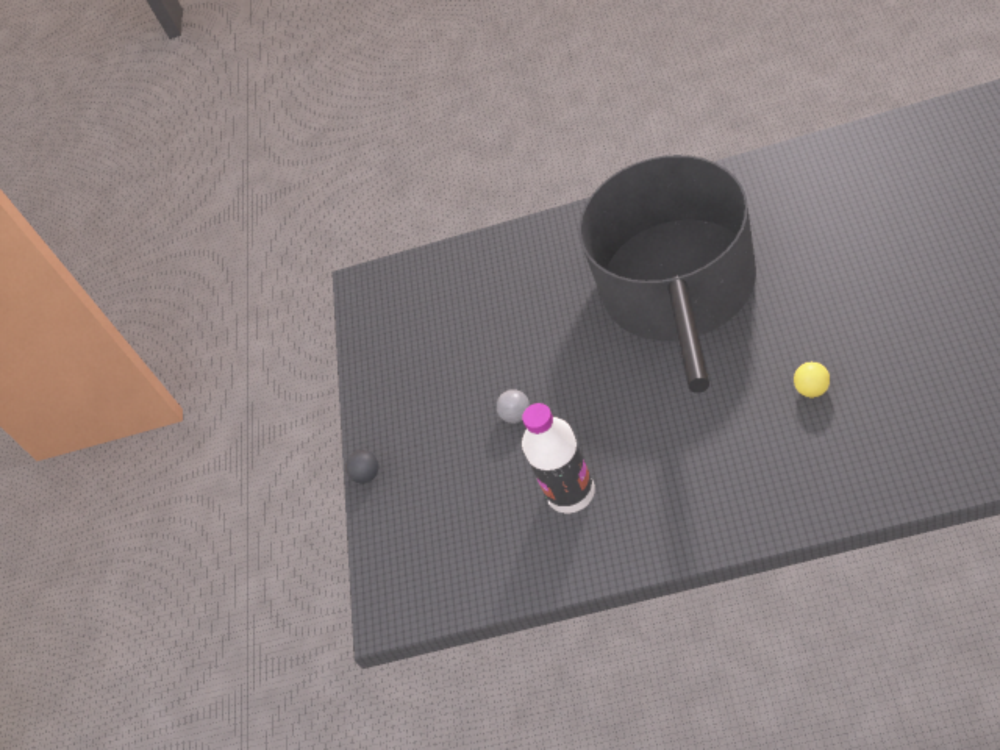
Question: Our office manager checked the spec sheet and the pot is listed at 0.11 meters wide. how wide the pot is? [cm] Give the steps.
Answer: Real span ≈ 11.0 cm (your figure)
Answer: 11.0 cm
